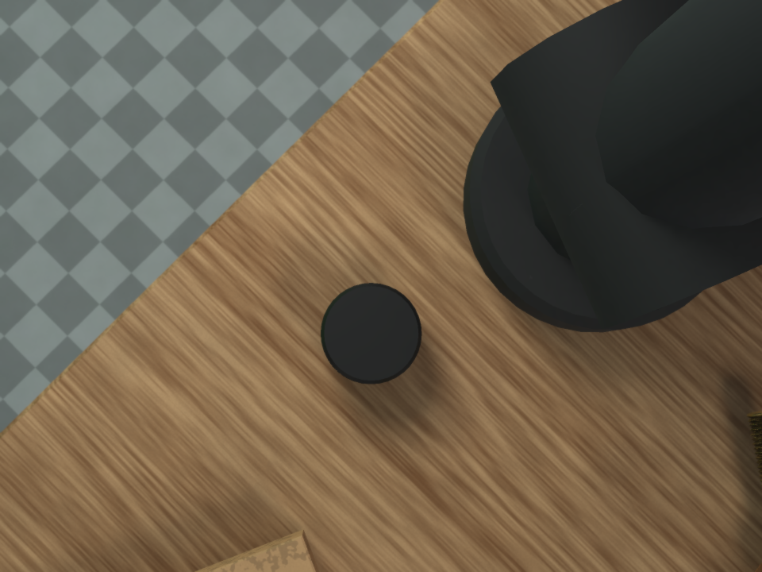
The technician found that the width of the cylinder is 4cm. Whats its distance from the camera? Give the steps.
Physical size ≈ 4.0 cm (as stated)
Opposite edges: (321, 333), (421, 333)
Size in the image = 421 - 321 = 100 px
Focal length ≈ 1280 px
Depth = focal length * physical size / size in the image = 1280 * 4.0 / 100 = 51.2 cm
